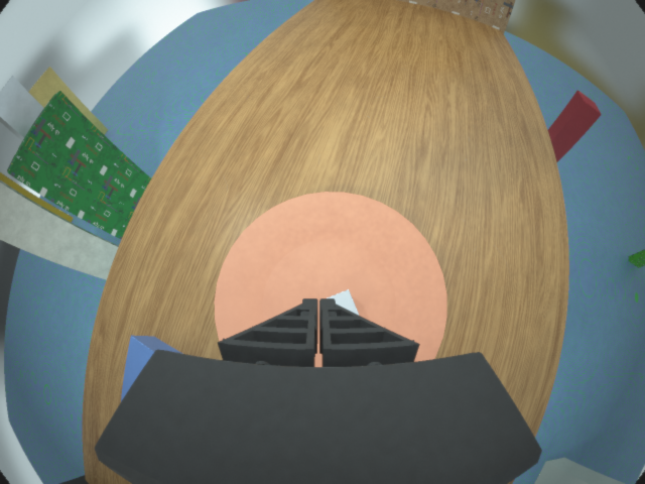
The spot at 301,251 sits 263 millimetres from the camera.
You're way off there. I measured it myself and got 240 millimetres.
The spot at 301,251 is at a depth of 240 millimetres.
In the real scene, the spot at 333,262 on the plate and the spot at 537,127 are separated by 426 millimetres, point to point.
